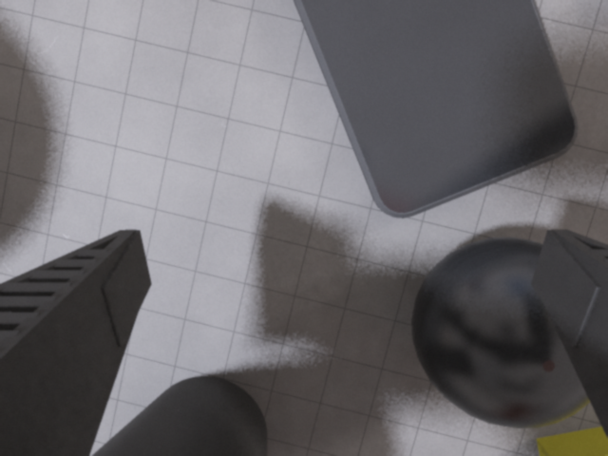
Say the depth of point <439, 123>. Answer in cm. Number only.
15.8
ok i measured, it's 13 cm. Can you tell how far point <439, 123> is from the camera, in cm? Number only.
13
